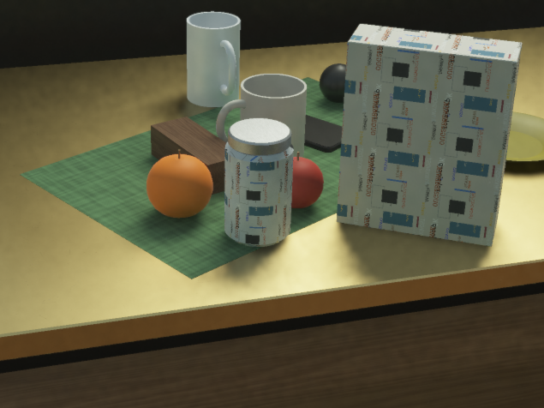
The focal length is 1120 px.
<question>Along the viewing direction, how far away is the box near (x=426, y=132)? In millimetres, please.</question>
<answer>Depth: 1164 millimeters.</answer>
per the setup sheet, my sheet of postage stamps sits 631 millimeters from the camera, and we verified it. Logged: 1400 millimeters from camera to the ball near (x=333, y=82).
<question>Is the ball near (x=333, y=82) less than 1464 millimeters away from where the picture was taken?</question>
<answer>Yes</answer>
